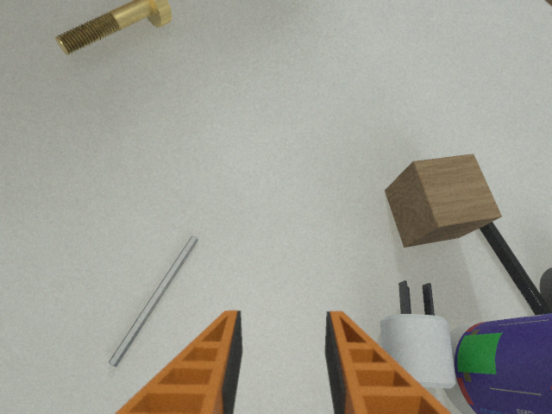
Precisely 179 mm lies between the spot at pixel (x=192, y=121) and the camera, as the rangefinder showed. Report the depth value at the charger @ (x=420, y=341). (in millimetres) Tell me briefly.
128 mm.
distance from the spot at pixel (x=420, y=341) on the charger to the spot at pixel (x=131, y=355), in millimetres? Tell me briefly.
107 mm
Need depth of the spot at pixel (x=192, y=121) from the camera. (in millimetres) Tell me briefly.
179 mm, going by the figure you gave.
